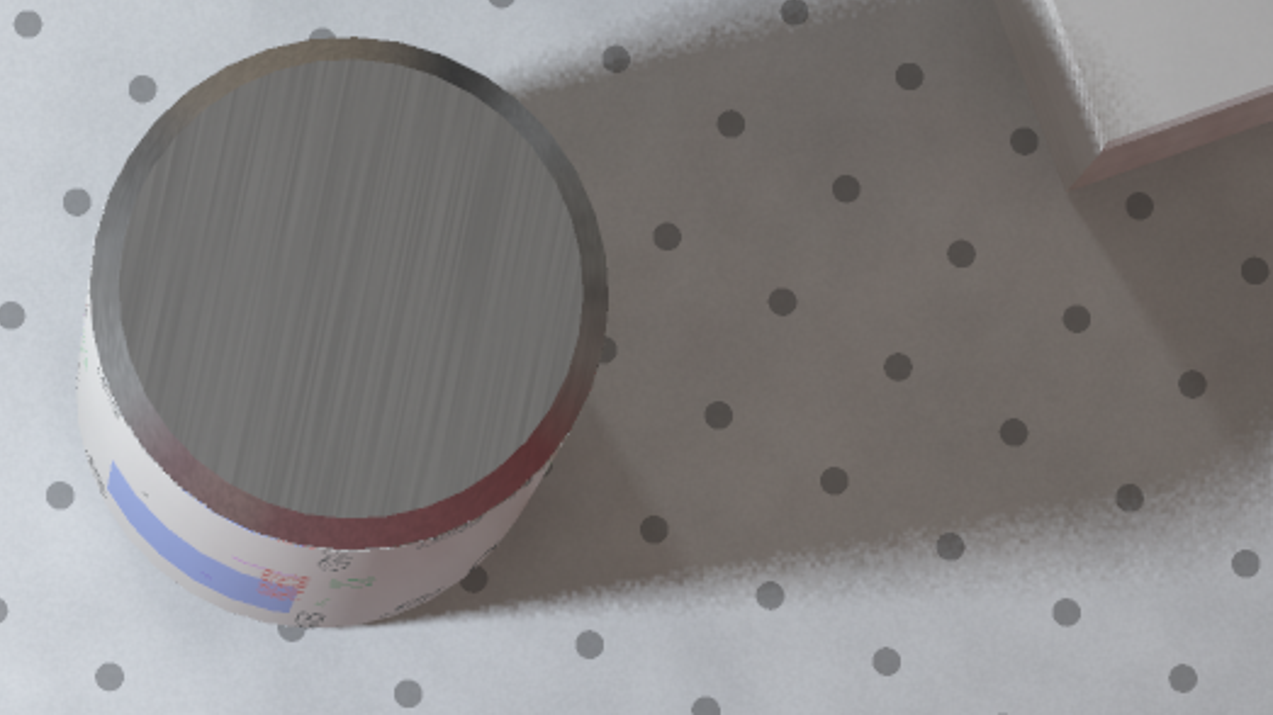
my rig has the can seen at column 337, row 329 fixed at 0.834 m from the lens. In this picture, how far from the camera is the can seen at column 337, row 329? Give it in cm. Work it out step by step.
Distance from the camera: about 83.4 cm (as stated)
Answer: 83.4 cm
